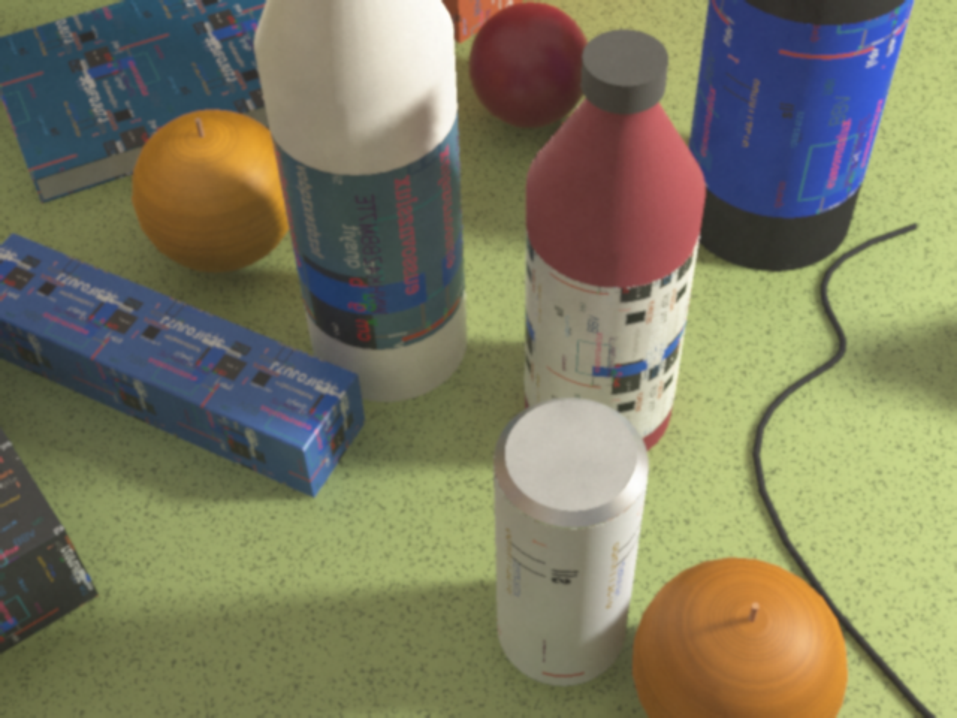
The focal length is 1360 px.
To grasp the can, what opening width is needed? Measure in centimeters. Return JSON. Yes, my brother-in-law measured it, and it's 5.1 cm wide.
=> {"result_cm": 5.1}
